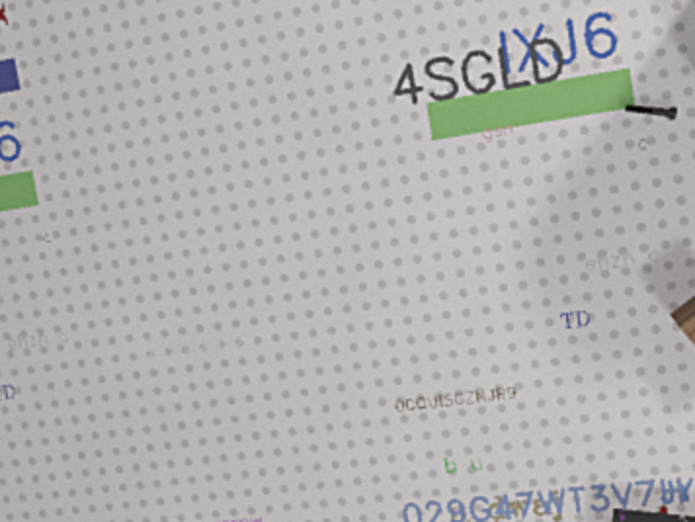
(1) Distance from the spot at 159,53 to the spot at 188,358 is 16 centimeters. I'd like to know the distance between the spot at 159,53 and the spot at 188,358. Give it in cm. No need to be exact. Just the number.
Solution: 16
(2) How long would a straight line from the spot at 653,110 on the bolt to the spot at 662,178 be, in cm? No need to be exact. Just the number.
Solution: 3
